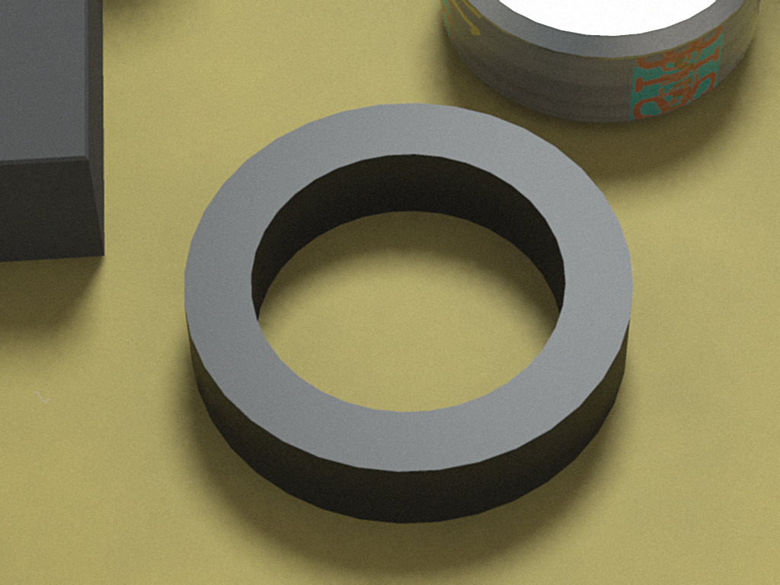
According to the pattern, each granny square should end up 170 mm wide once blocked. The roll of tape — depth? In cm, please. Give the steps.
Real size ≈ 10.6 cm
Opposite edges: (185, 313), (630, 313)
Size in the image = 630 - 185 = 445 px
Focal length ≈ 2810 px
Distance from the camera = focal length * real size / size in the image = 2810 * 10.6 / 445 = 66.9 cm
